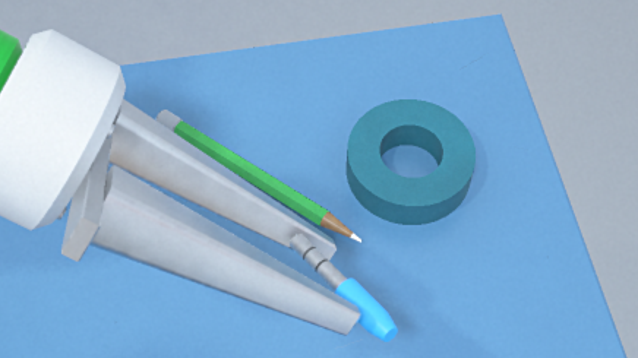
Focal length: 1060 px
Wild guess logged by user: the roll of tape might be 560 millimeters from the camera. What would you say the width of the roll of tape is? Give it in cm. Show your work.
Distance from the camera ≈ 53.0 cm
Edges: (347, 162), (474, 162)
Size in pixels = 474 - 347 = 127 px
True size = distance from the camera × size in pixels / focal length = 53.0 × 127 / 1060 = 6.3 cm
